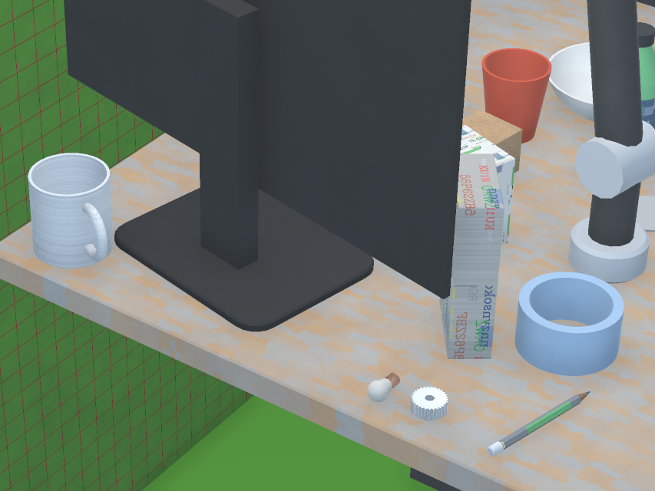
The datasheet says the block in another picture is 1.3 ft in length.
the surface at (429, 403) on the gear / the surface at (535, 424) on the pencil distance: 0.3 ft
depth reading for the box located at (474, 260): 5.6 ft
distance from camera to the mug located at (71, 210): 6 ft
